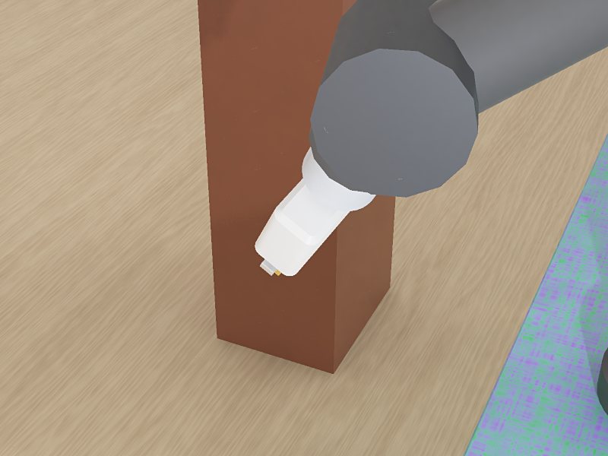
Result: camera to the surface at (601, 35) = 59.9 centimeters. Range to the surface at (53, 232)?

237.8 centimeters

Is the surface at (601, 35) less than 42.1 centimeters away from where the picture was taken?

nope

